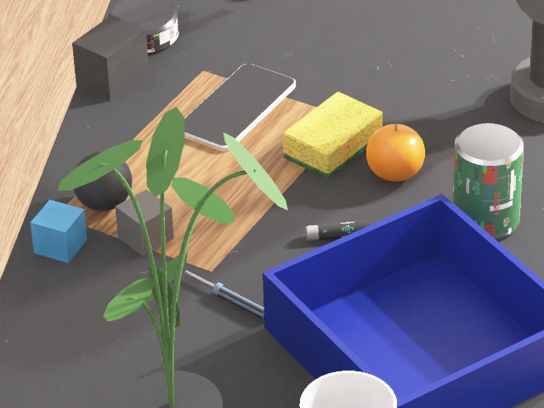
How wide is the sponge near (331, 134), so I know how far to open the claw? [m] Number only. 0.07
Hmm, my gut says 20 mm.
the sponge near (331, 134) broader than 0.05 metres Yes
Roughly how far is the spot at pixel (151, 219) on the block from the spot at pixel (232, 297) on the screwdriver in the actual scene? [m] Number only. 0.13
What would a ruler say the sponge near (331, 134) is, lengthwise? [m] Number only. 0.11
